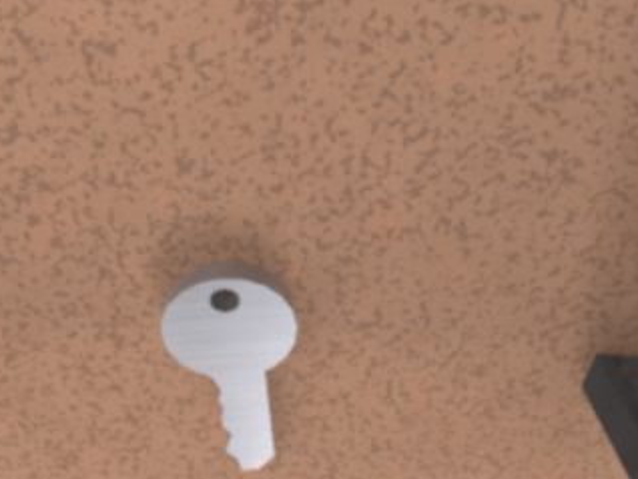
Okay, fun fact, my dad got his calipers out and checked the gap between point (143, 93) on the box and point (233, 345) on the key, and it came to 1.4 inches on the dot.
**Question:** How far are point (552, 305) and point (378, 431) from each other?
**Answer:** approximately 1.3 inches

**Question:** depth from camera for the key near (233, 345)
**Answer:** approximately 3.4 inches

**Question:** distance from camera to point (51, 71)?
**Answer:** approximately 2.5 inches

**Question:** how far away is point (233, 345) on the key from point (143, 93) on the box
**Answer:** 1.4 inches

